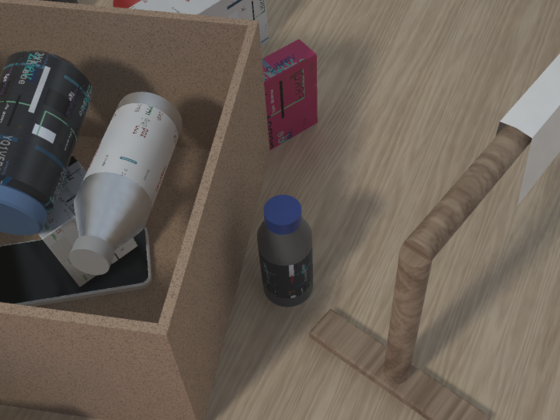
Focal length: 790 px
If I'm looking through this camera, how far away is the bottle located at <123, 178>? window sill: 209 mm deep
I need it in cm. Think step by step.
True size ≈ 5.6 cm
Edges: (87, 170), (156, 197)
Size in the image = √((156 - 87)² + (197 - 170)²) = 74 px
Distance from the camera = focal length · true size / size in the image = 790 · 5.6 / 74 = 59.8 cm
